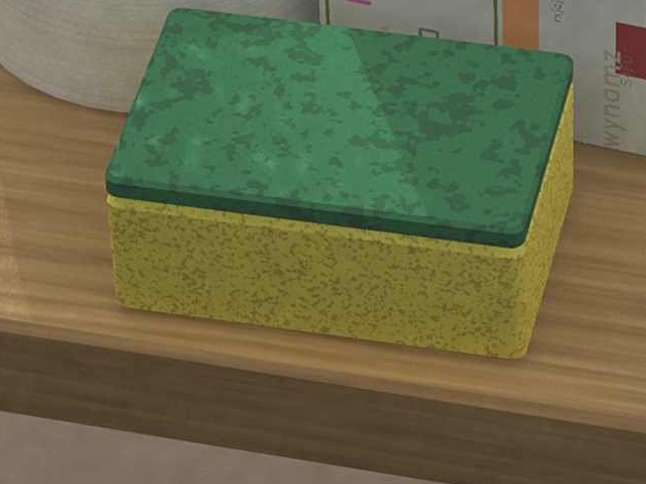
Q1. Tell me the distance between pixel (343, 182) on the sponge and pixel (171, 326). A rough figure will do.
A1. 5 cm

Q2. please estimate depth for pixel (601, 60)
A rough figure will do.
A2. 102 cm

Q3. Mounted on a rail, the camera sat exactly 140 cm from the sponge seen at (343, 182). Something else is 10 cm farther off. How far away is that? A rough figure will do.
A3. 150 cm

